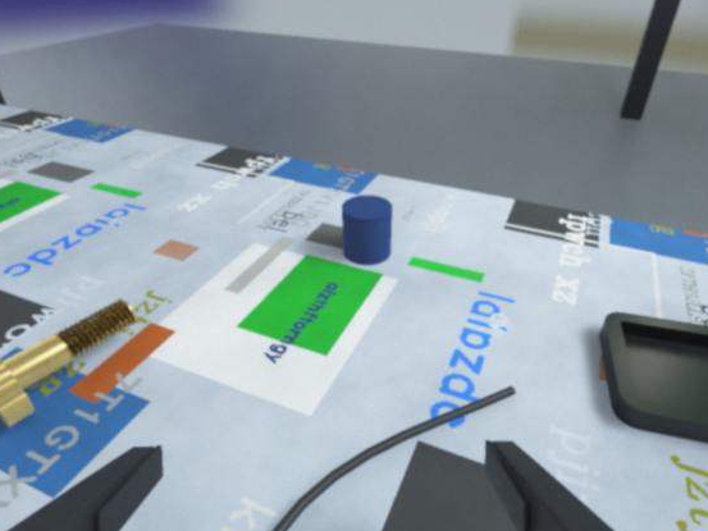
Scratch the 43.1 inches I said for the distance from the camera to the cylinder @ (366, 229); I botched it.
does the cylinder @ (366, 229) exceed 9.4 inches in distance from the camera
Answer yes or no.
yes
